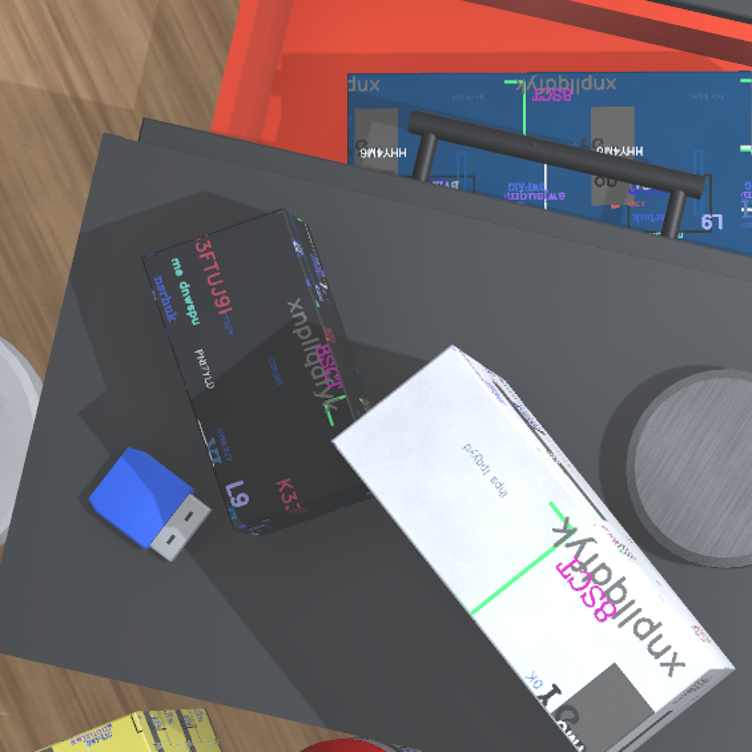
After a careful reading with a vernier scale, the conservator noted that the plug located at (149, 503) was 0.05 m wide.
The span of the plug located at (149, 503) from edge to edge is 0.05 m.
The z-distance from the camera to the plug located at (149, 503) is 1.96 m.
